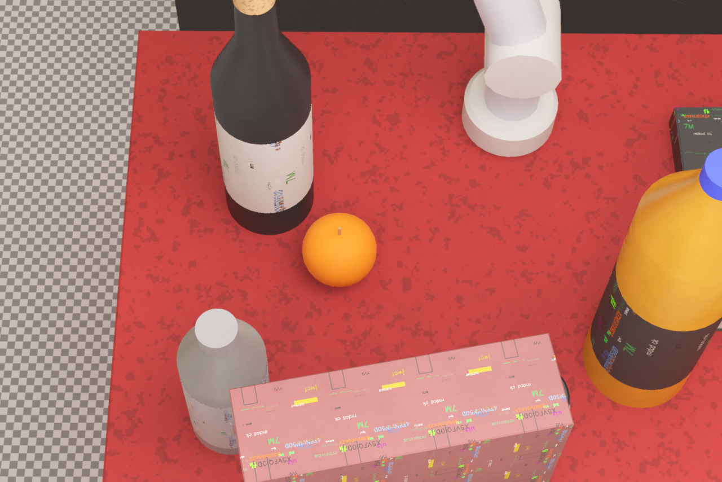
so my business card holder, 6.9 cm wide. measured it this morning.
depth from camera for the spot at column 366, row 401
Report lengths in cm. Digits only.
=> 85
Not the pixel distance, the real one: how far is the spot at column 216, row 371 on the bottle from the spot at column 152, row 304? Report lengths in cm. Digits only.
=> 19.9
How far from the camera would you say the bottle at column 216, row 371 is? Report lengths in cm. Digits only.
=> 101.7
